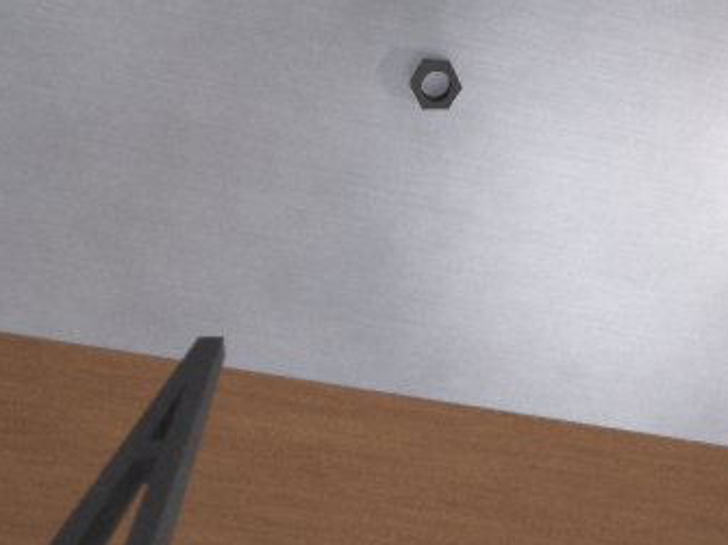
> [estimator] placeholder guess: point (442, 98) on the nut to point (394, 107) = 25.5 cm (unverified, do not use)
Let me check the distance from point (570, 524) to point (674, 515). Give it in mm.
227
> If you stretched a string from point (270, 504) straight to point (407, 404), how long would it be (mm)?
396
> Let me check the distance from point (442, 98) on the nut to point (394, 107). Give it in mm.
22
